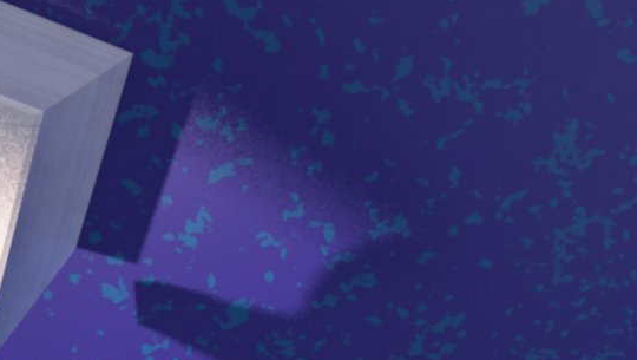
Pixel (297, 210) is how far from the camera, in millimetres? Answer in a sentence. Relative to the camera, pixel (297, 210) sits at a depth of 129 mm.
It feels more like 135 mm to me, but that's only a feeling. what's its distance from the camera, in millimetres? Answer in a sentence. The range from the camera to pixel (297, 210) is 129 mm.
